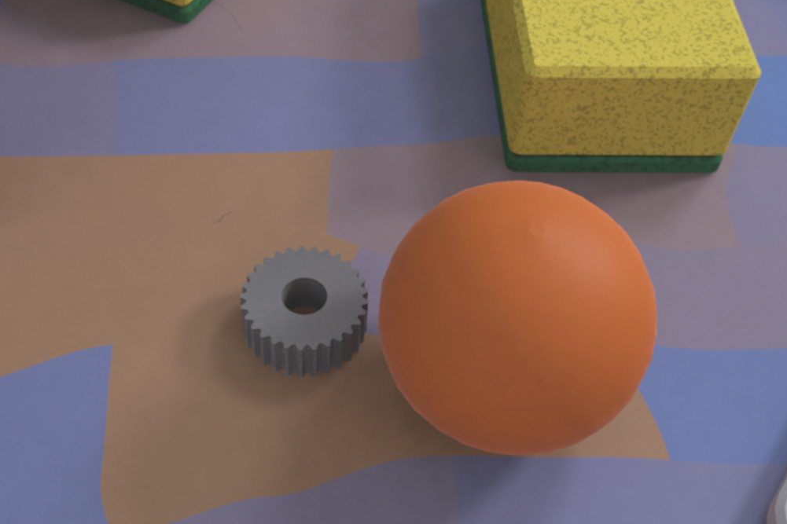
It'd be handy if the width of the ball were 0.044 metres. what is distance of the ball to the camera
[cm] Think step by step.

True span ≈ 5.3 cm
Edge pixels: (393, 255), (641, 379)
Span in the image = √((641 - 393)² + (379 - 255)²) = 277 px
Focal length ≈ 1020 px
Depth = focal length · true span / span in the image = 1020 · 5.3 / 277 = 19.5 cm
